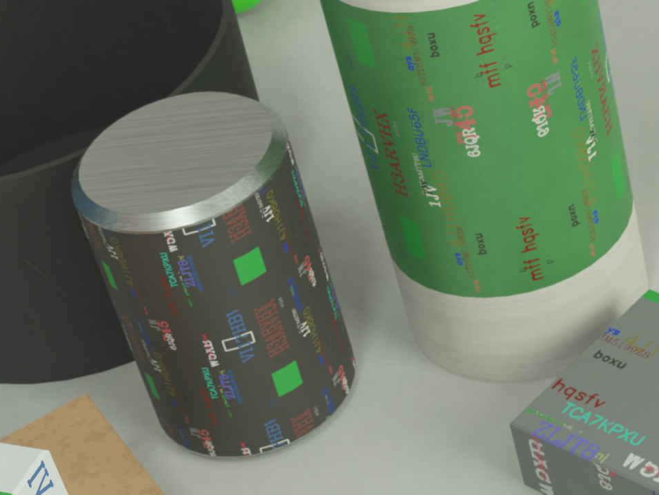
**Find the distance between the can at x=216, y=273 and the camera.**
Somewhere near 66.1 centimetres.

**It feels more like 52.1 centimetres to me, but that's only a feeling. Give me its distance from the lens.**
Looks like 66.1 centimetres.

